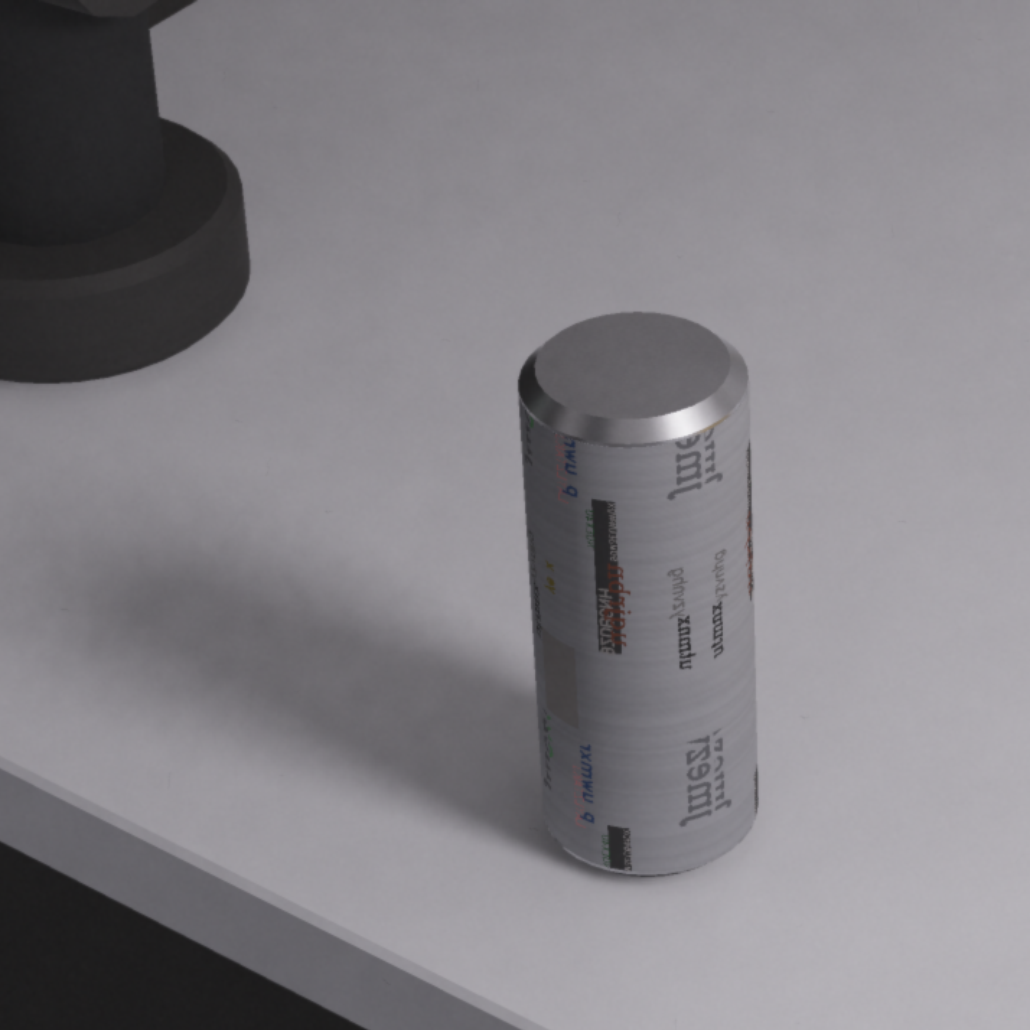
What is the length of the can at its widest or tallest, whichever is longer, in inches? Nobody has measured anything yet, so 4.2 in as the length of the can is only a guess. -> About 5.5 in.
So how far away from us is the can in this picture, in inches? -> Depth: 38.5 in.
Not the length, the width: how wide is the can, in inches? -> Just about 2.1 in.
